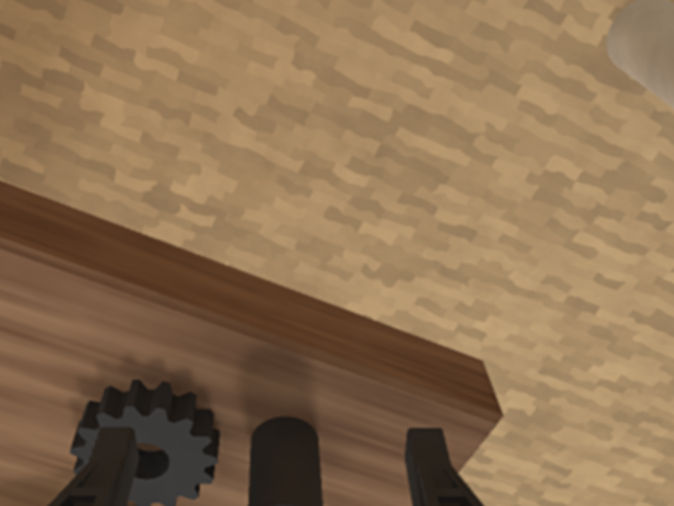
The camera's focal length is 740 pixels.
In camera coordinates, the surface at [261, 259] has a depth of 104 cm.
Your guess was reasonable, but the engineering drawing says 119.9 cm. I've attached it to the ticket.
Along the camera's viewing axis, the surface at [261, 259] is 119.9 cm out.
